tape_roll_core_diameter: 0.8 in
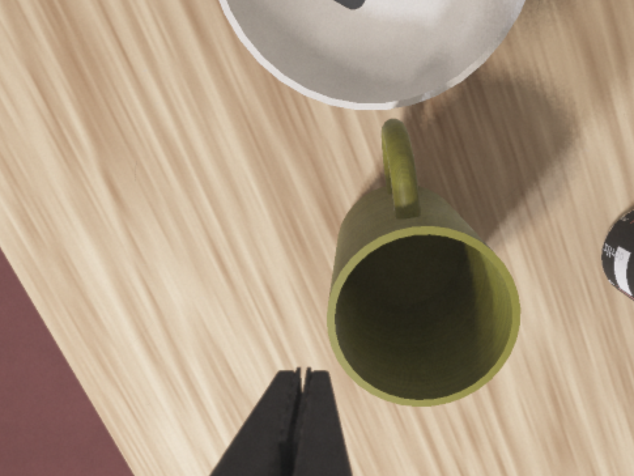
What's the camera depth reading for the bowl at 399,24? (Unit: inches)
~10.5 in
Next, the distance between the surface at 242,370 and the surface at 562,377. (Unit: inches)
~7.6 in
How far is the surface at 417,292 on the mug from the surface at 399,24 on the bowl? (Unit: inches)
~5.6 in
